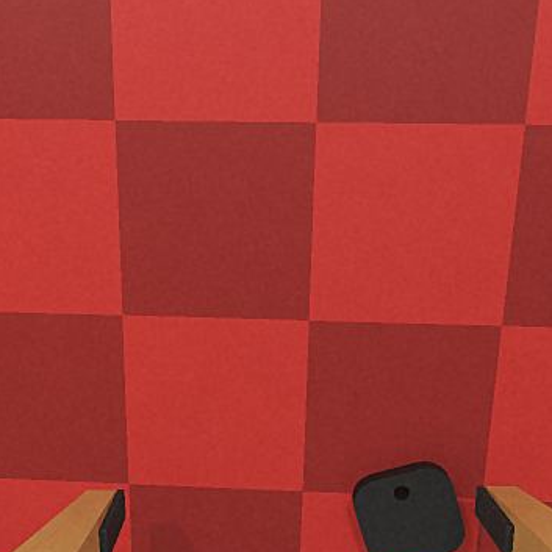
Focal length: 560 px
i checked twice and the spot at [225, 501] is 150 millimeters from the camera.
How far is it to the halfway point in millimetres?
75

